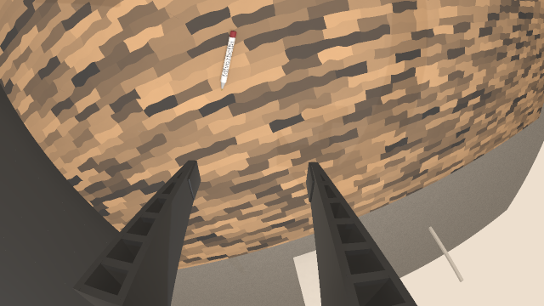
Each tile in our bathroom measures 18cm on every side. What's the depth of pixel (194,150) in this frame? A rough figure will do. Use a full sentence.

Along the camera's viewing axis, pixel (194,150) is 44cm out.

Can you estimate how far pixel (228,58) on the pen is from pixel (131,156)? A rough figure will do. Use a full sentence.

The distance from pixel (228,58) on the pen to pixel (131,156) is 28cm.

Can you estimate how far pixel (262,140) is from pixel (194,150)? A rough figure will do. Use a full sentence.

The Euclidean distance from pixel (194,150) to pixel (262,140) measures 13cm.

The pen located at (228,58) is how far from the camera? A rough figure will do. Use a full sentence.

The pen located at (228,58) is at a depth of 34cm.

